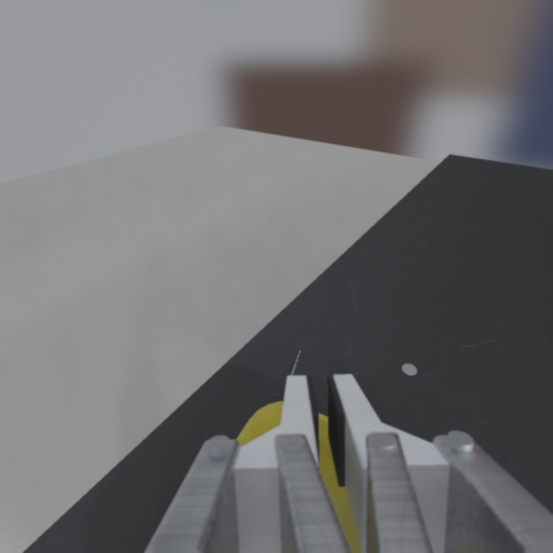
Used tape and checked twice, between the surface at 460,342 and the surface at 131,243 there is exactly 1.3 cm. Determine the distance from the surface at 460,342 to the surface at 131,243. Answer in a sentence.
I think there's been a mix-up: it looks like 251.2 cm, not 1.3 cm.

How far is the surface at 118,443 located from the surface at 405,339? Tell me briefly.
Straight line: 126 cm.

